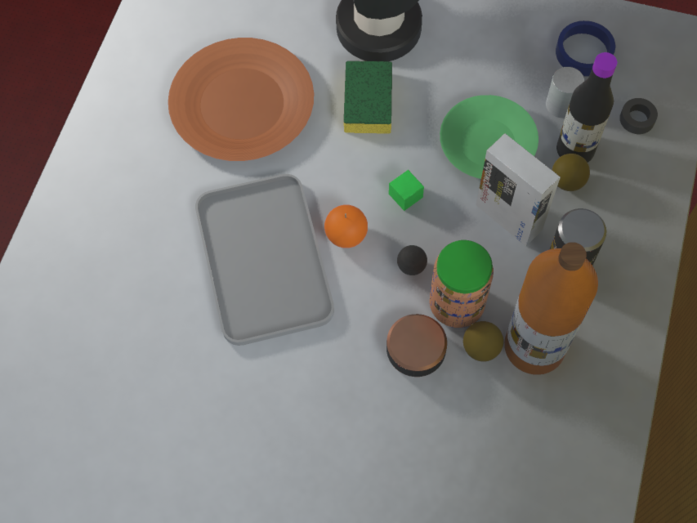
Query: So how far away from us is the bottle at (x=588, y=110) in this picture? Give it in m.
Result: Around 1.51 m.
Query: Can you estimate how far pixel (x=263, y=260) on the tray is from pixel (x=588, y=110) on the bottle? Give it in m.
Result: Around 0.52 m.
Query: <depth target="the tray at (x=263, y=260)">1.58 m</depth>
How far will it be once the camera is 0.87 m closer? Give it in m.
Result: 0.71 m.
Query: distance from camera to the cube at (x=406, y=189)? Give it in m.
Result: Around 1.59 m.
